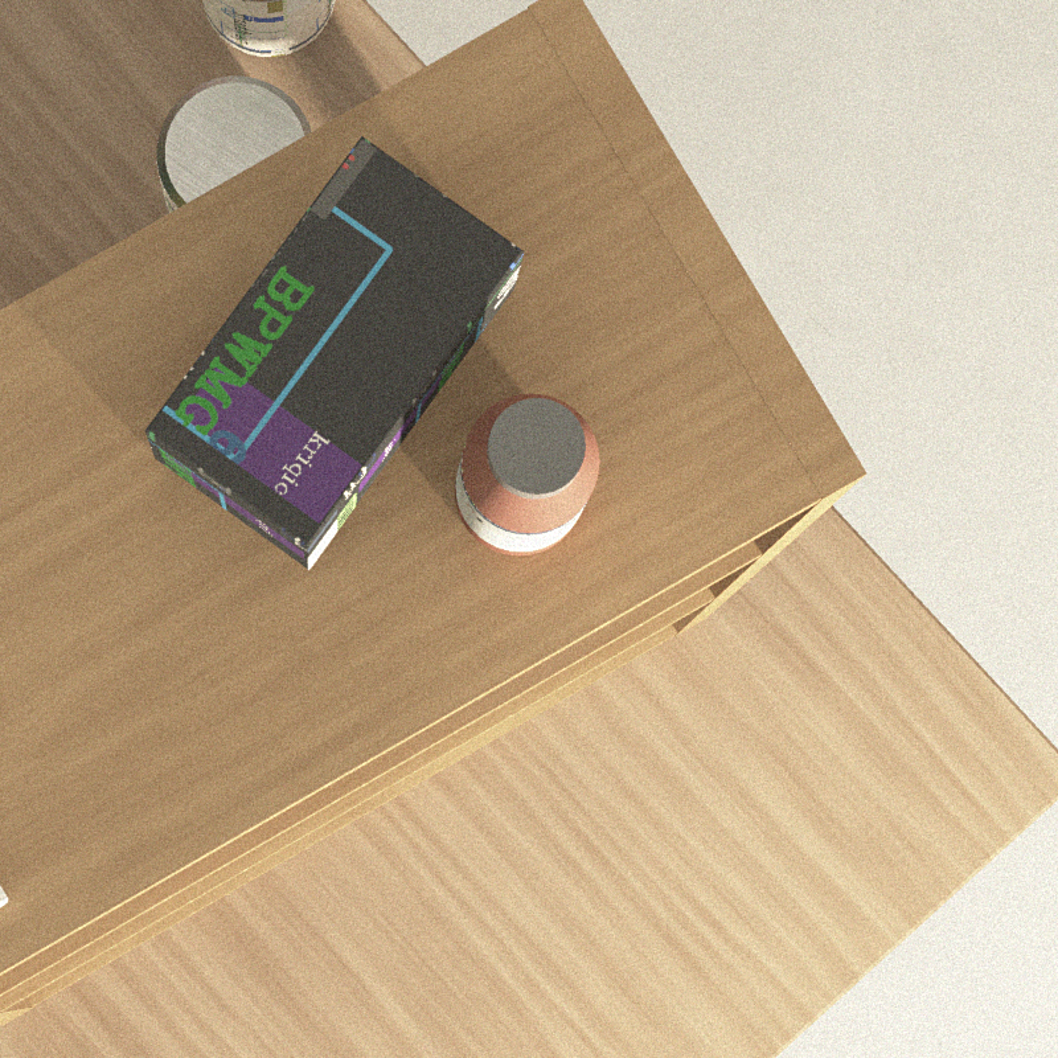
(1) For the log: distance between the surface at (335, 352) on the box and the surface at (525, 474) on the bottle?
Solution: 9 centimeters
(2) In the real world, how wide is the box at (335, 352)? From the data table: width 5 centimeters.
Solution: 5 centimeters
